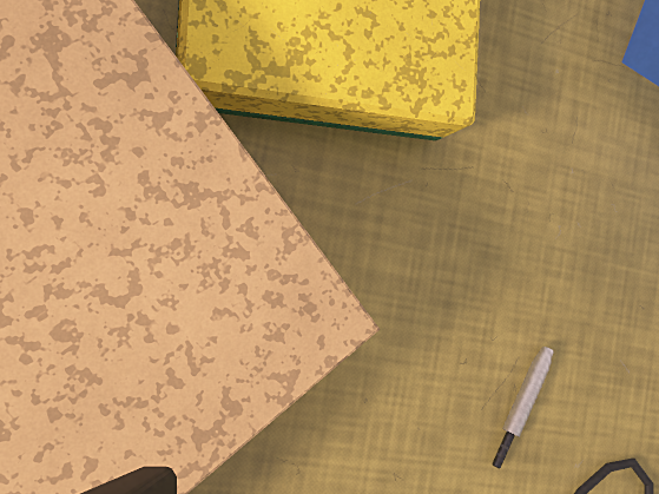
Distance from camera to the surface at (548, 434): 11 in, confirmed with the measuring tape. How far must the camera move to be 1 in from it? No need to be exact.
10 in.

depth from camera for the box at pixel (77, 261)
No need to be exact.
7 in.

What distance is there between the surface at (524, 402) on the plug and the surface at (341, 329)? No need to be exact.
4 in.

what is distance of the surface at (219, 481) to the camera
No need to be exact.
10 in.

